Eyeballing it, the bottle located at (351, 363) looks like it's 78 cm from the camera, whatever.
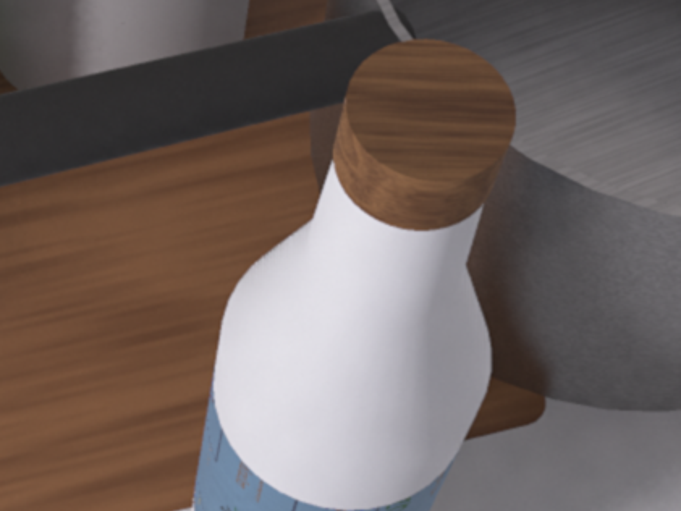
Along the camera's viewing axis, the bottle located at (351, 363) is 37 cm out.
